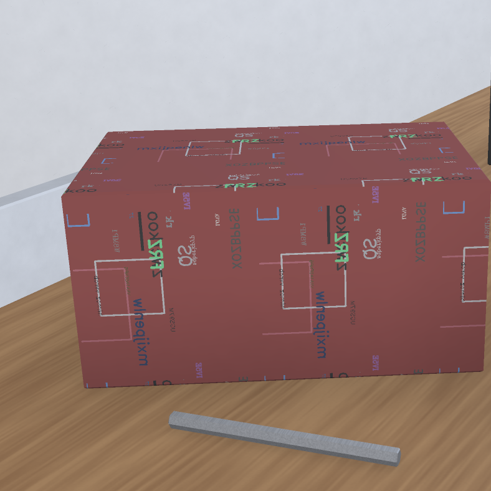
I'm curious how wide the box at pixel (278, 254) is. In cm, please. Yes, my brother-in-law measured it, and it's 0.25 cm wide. It looks closer to 13.2 cm, so I'd double-check that 0.25 cm.
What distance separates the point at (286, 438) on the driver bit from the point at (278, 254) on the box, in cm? about 5.9 cm
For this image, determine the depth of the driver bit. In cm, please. about 27.5 cm
